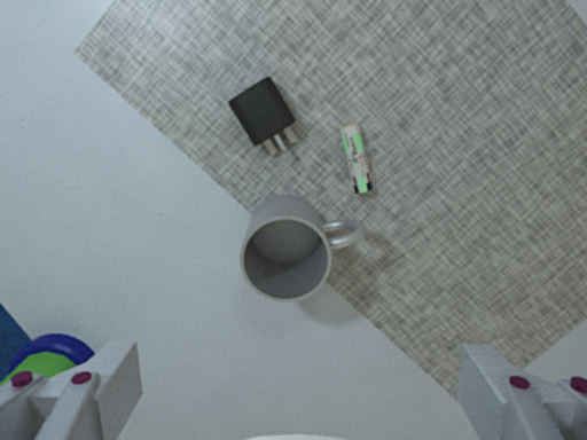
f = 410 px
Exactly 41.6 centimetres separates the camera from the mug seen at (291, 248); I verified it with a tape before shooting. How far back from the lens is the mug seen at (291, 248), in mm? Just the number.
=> 416
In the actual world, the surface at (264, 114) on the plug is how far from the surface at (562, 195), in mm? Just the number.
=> 311
